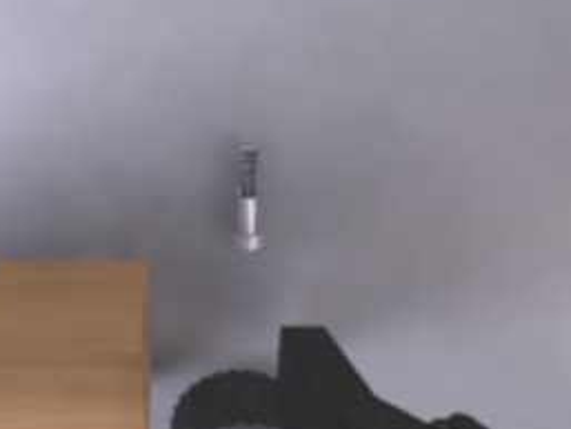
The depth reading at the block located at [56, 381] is 106mm.
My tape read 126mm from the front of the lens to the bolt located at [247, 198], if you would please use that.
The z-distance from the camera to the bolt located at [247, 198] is 126mm.
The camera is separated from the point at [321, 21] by 118mm.
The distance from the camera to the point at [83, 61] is 112mm.
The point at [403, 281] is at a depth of 146mm.
